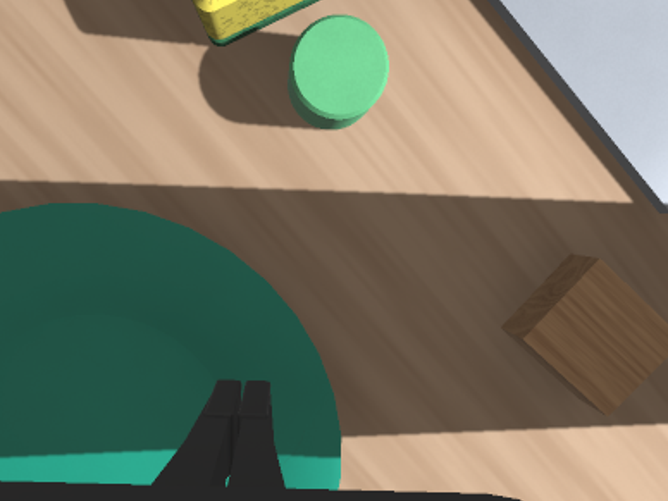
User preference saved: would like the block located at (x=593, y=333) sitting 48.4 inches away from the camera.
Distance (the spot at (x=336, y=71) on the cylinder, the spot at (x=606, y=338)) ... 4 inches
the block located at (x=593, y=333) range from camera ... 6.6 inches
